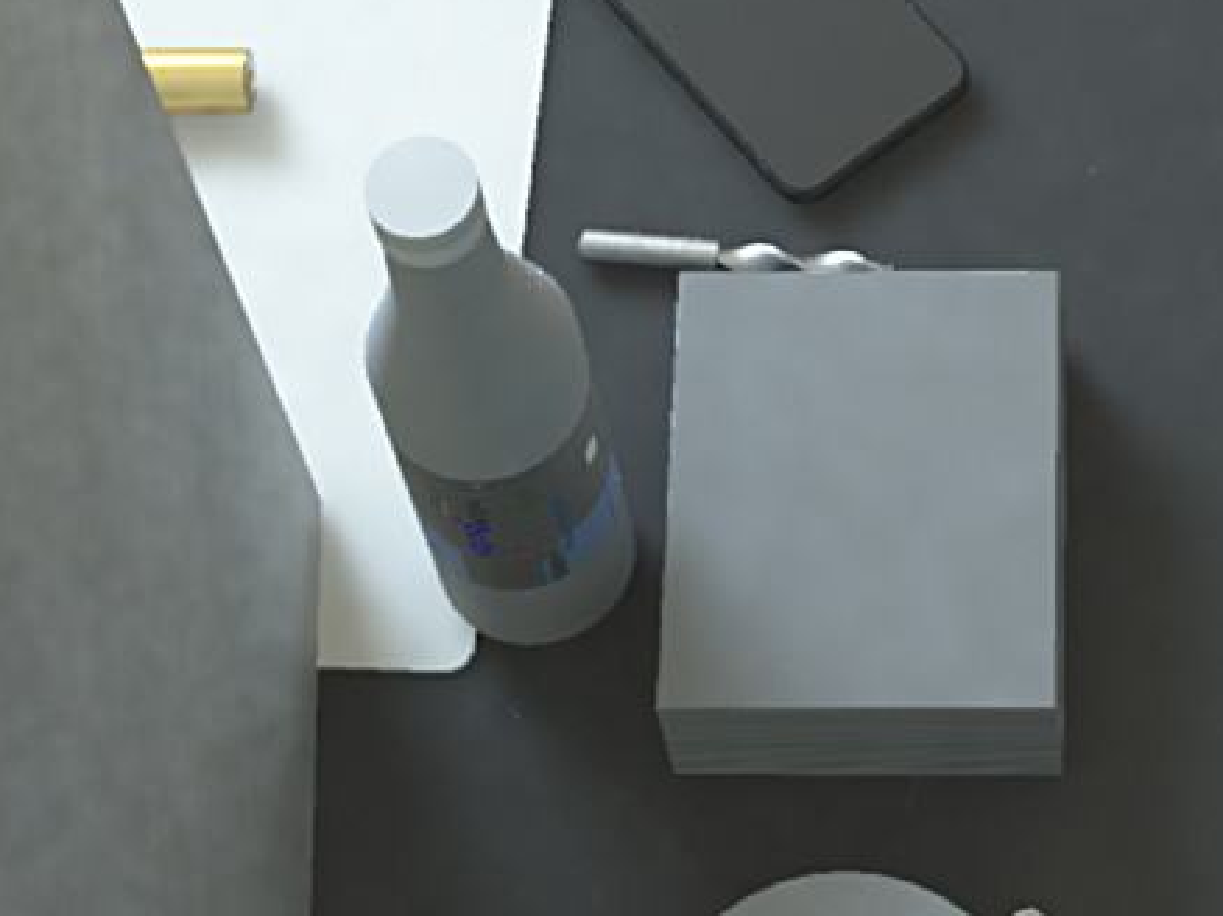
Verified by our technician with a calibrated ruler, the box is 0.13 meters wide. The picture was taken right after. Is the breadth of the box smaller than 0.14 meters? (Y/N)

Y

